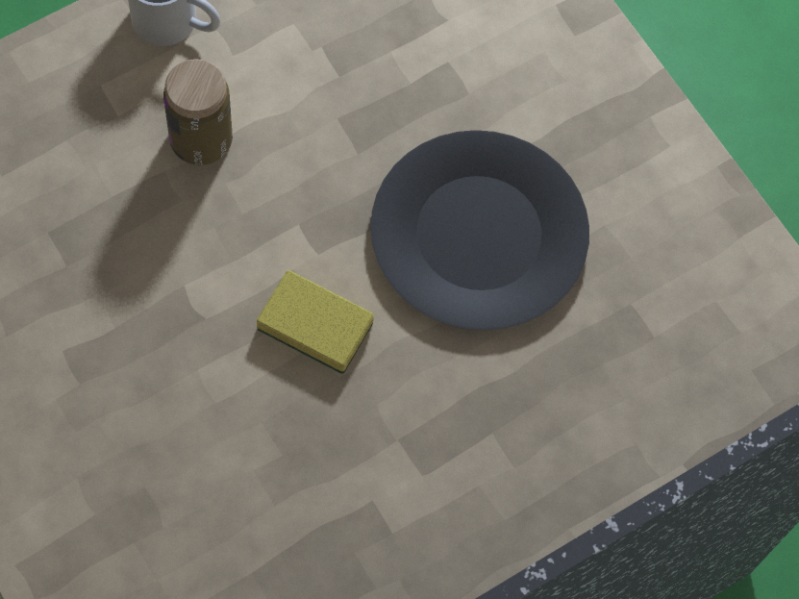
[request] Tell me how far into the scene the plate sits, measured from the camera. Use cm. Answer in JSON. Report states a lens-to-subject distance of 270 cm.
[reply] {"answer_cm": 270}
